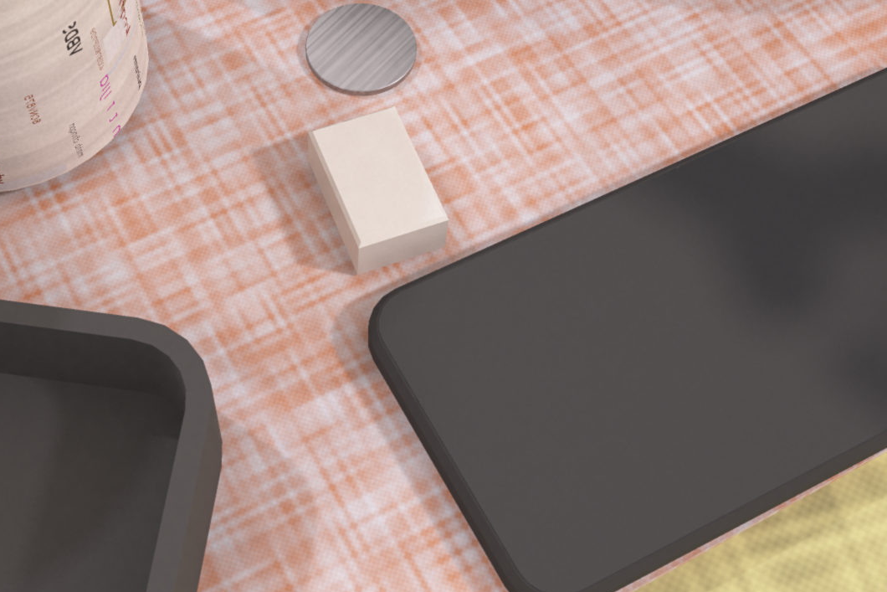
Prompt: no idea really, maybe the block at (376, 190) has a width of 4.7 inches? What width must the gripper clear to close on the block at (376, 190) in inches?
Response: 0.8

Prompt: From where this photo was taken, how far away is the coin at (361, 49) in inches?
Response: 11.7

